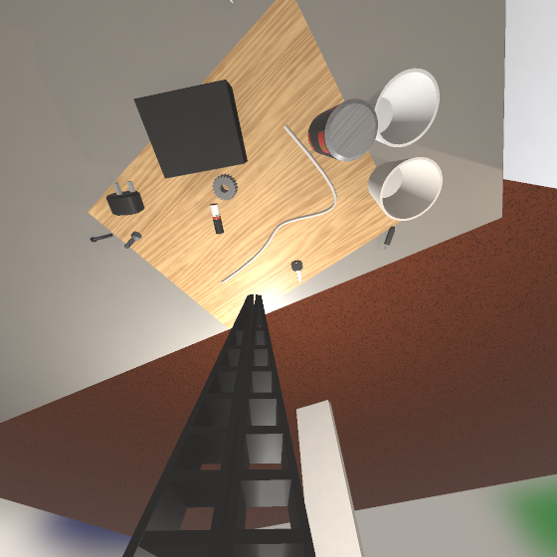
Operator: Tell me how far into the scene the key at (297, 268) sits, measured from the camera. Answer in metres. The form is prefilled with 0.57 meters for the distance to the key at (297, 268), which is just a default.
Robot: ~0.455 meters
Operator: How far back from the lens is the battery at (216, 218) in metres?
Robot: ~0.388 meters
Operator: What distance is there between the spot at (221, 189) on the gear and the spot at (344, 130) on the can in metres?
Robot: ~0.206 meters
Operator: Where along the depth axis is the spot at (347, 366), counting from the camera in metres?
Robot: ~1.616 meters
